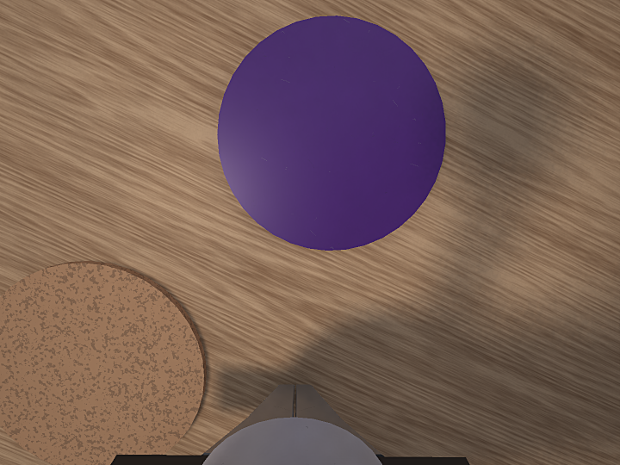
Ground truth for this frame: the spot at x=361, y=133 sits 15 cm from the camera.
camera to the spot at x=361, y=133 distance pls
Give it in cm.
15 cm
